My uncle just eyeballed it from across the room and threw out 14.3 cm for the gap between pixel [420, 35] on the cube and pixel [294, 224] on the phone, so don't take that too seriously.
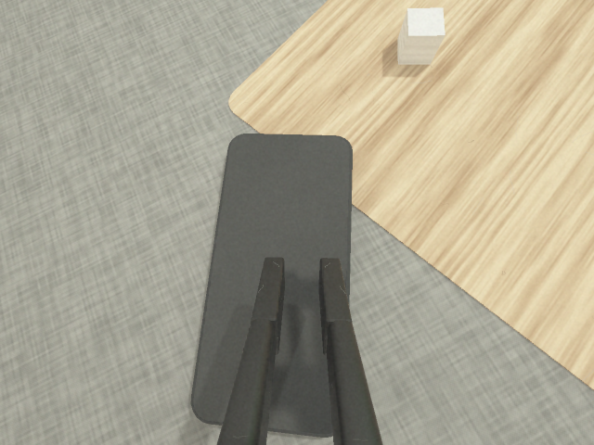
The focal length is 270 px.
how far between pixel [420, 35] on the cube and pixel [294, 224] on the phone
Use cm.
Straight line: 12.5 cm.

